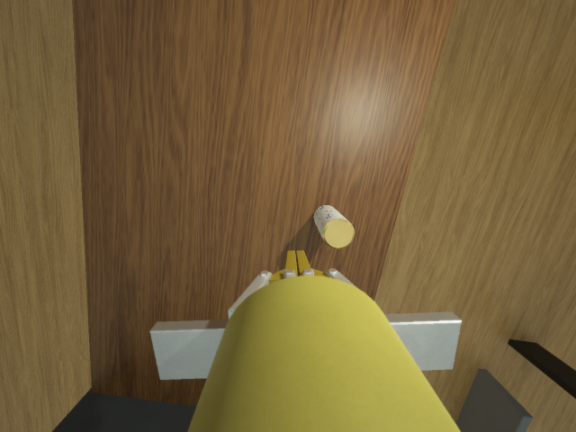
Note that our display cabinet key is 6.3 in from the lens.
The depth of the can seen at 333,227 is 13.9 in.
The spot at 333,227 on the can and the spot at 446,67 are 55.8 in apart.
